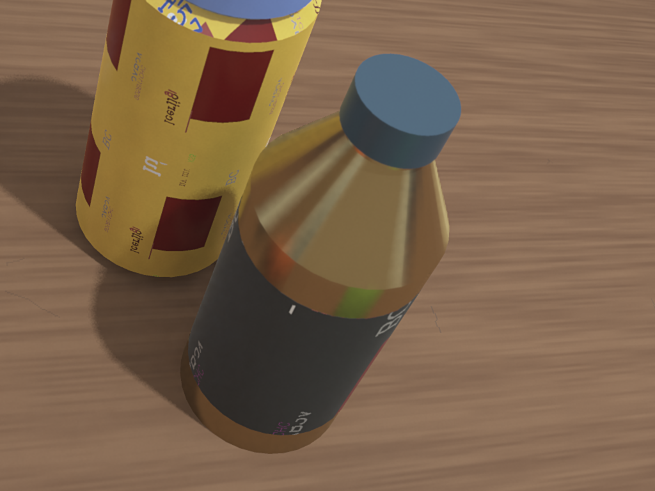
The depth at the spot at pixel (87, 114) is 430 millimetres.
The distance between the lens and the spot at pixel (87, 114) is 430 millimetres.
